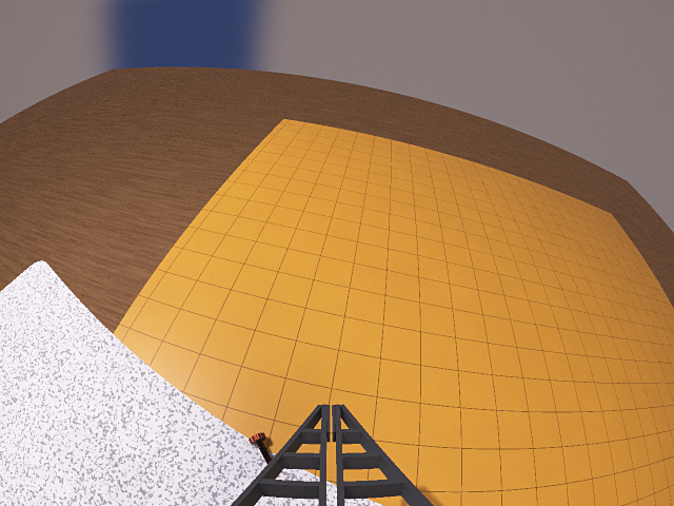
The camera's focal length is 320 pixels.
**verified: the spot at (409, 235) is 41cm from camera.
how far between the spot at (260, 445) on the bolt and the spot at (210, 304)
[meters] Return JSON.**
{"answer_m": 0.142}

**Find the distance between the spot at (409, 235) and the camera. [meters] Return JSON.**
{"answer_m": 0.41}

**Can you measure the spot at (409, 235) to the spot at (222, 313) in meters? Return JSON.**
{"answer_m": 0.249}

